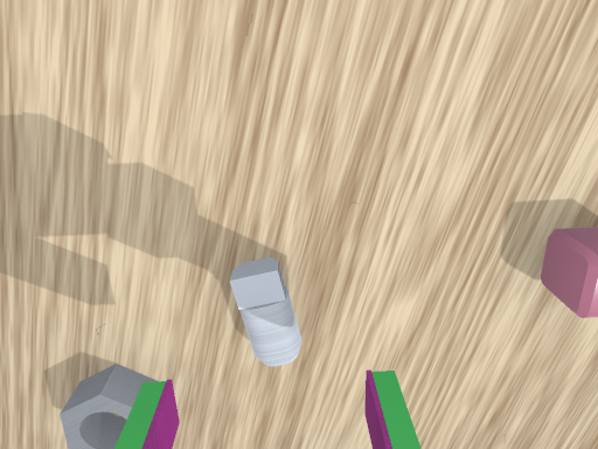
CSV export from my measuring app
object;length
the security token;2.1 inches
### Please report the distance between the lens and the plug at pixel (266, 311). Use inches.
approximately 6.9 inches

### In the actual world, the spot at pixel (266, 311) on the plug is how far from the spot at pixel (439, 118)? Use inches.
approximately 4.1 inches

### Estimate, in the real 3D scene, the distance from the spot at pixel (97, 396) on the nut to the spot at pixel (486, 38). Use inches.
approximately 8.5 inches

